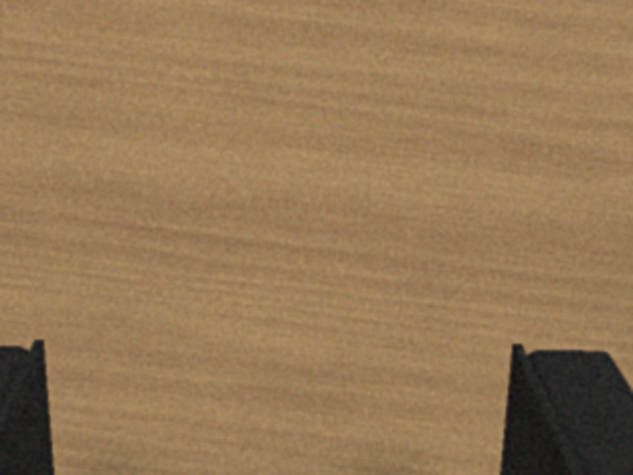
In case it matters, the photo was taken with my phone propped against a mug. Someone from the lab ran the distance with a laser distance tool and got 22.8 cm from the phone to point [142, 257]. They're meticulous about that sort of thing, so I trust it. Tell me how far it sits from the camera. 22.8 cm
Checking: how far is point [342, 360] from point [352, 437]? Around 2 cm
